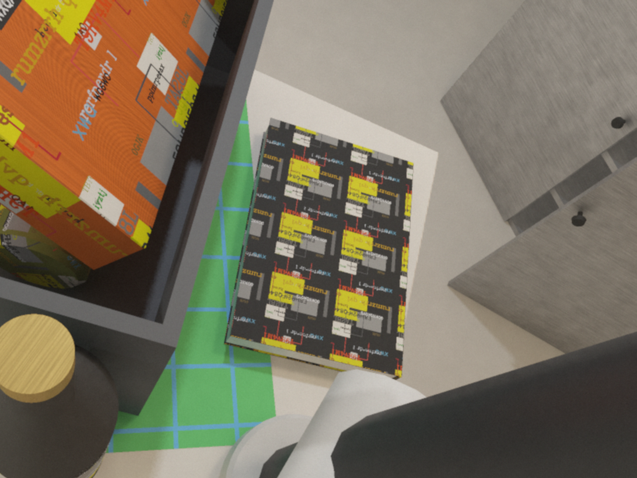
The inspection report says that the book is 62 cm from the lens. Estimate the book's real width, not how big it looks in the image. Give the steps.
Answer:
Distance: about 62.0 cm (from the question)
Endpoints: (244, 233), (408, 263)
Apparent size = sqrt((408 - 244)^2 + (263 - 233)^2) = 167 px
Focal length: about 600 px
Physical size = distance * apparent size / focal length = 62.0 * 167 / 600 = 17.3 cm
